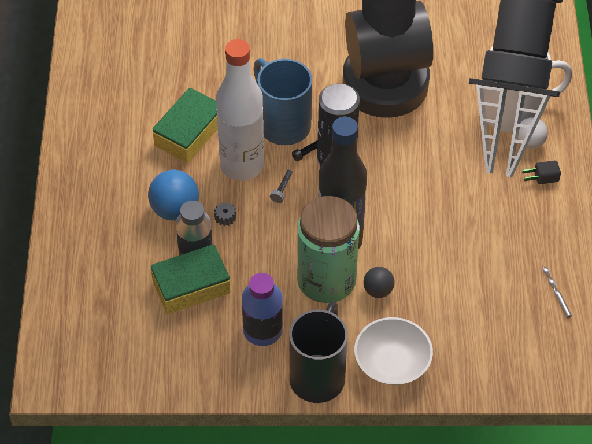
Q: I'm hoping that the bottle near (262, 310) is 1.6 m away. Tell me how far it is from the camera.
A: 1.93 m
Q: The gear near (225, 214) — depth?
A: 2.09 m
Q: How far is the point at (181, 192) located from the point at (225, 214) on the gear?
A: 0.07 m
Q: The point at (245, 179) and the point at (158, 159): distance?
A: 0.12 m
